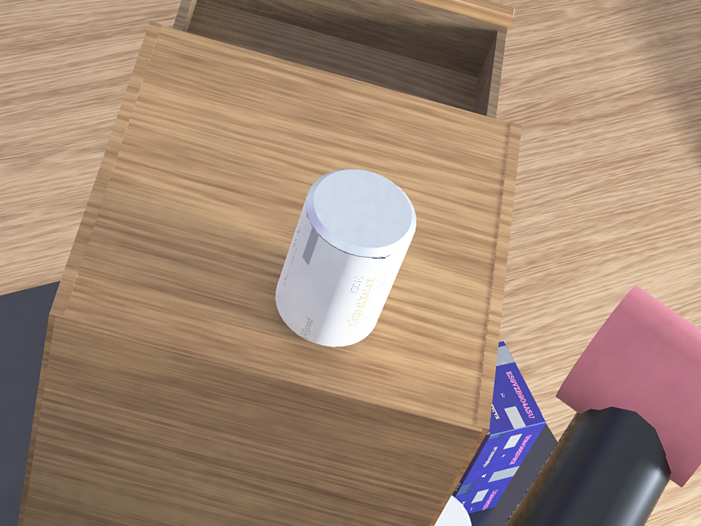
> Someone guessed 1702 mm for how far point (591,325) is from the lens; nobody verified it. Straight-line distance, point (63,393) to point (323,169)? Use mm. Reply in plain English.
Straight line: 255 mm.
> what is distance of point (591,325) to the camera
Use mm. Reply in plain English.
The depth is 2747 mm.
